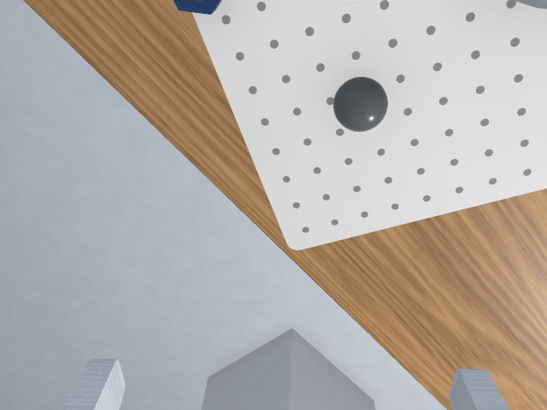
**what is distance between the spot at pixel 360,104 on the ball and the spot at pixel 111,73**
19.4 cm

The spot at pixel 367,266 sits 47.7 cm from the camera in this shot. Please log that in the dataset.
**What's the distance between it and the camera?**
47.7 cm

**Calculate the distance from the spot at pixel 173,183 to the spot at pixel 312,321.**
73.8 cm

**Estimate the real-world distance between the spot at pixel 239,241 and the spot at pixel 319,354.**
59.2 cm

